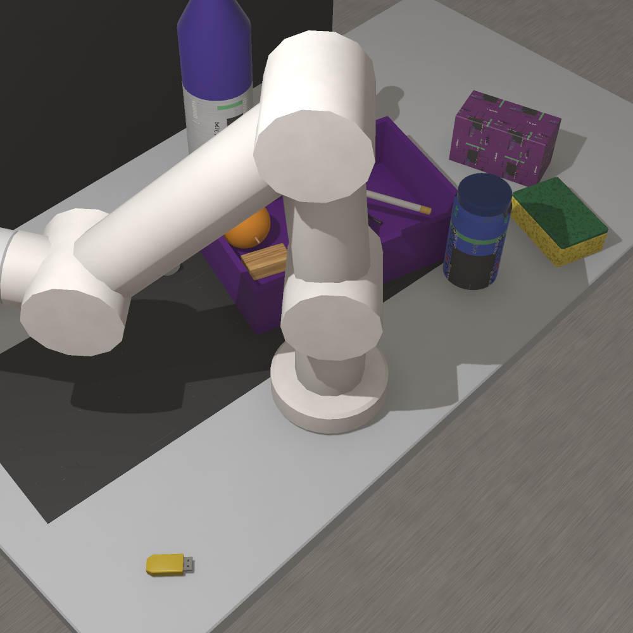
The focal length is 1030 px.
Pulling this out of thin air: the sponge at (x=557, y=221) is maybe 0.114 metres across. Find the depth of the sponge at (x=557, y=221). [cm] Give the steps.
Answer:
Actual span ~ 8.3 cm
Opposite edges: (533, 242), (580, 200)
Apparent span = sqrt((580 - 533)**2 + (242 - 200)**2) = 63 px
Depth = focal length * actual span / apparent span = 1030 * 8.3 / 63 = 135.7 cm
